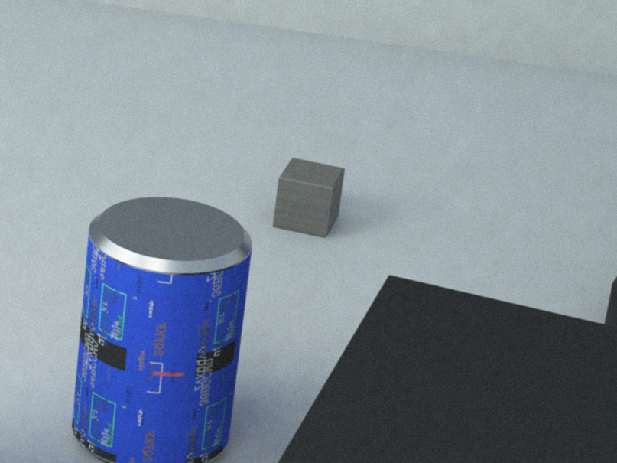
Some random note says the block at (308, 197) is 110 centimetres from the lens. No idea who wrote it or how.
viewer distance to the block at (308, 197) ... 133 centimetres.
